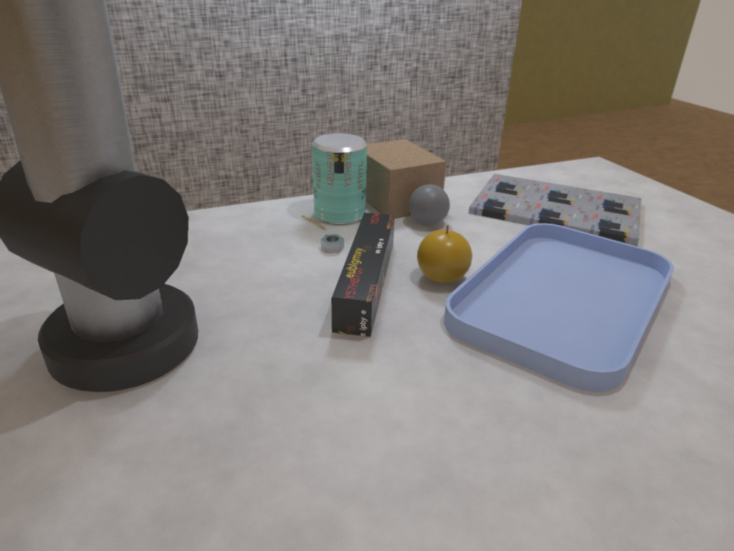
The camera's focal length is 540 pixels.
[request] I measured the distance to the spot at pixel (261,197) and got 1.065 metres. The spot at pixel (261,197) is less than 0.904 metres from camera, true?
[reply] Nope.
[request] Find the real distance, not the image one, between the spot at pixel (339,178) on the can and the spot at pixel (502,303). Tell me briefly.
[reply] Straight line: 0.25 metres.
